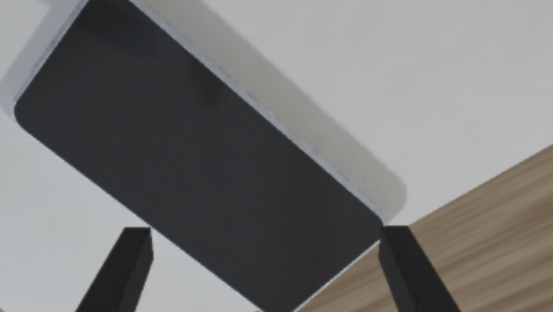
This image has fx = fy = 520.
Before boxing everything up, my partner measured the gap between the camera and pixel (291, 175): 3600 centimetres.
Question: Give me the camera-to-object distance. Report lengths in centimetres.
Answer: About 21 centimetres, going by the photo. Is 3600 centimetres a typo?

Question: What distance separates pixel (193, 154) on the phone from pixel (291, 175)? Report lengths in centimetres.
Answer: 4 centimetres

